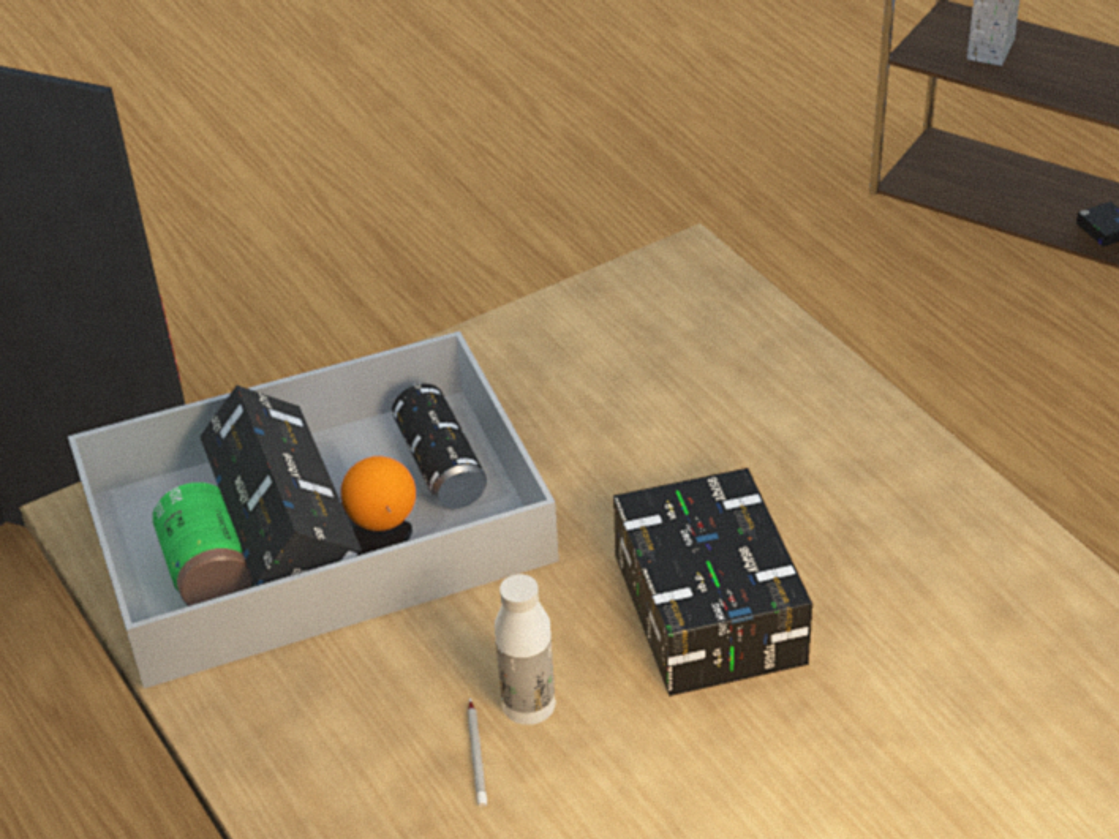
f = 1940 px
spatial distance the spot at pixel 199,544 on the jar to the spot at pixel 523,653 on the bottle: 0.32 m
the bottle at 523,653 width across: 0.04 m
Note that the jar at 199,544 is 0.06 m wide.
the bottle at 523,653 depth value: 1.45 m
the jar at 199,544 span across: 0.06 m
